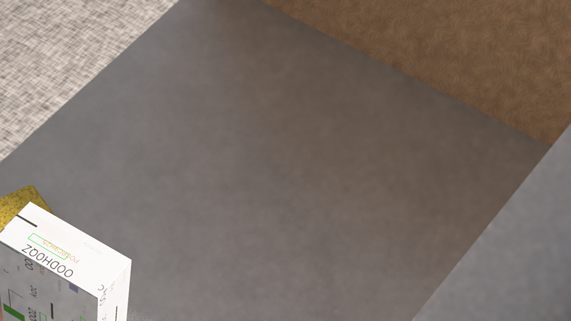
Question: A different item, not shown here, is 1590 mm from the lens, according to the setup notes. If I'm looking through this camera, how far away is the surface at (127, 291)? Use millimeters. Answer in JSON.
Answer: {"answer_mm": 641}

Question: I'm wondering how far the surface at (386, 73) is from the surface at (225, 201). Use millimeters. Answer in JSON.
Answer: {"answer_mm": 288}

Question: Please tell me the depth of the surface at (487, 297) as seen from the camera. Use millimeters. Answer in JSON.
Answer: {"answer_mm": 314}

